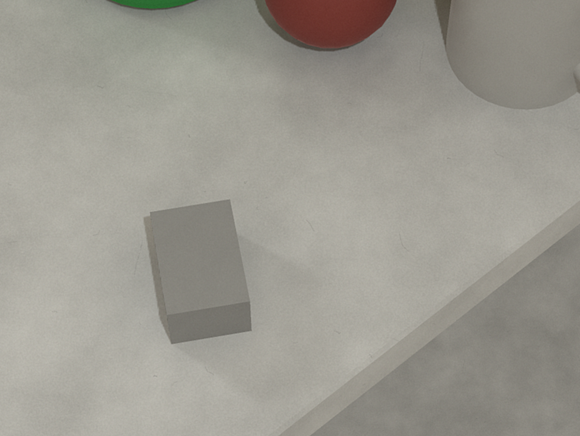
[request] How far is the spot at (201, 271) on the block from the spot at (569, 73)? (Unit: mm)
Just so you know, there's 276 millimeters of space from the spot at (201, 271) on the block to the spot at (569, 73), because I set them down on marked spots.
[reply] 276 millimeters.
